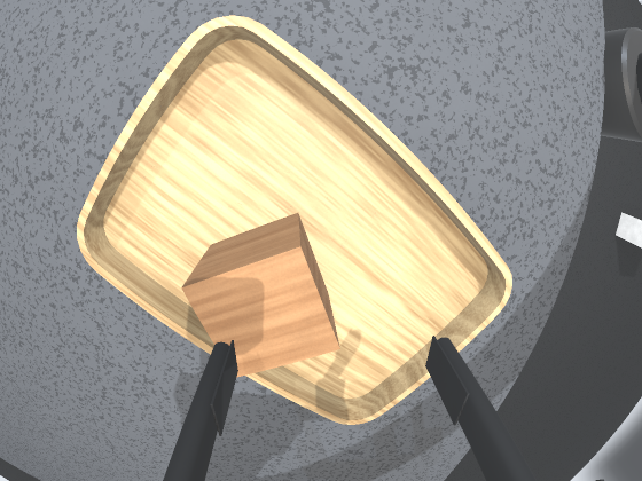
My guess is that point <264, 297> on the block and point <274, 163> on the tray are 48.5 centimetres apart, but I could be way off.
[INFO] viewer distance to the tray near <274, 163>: 13.9 centimetres
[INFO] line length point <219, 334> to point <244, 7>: 14.6 centimetres
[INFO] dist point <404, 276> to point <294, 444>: 16.4 centimetres
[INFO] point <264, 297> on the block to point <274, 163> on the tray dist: 6.3 centimetres
